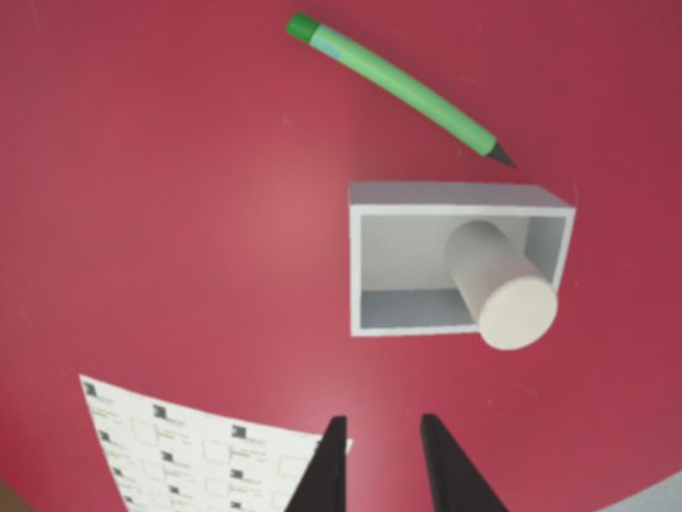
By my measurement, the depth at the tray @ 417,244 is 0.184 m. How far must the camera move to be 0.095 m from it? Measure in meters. 0.089 m
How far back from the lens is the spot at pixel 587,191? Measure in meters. about 0.173 m
